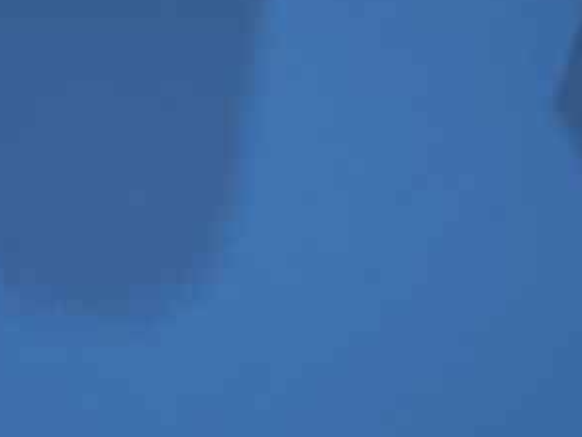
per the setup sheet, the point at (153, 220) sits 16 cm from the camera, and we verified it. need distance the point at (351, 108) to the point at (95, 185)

6.2 cm

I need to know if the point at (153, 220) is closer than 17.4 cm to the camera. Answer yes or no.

Yes

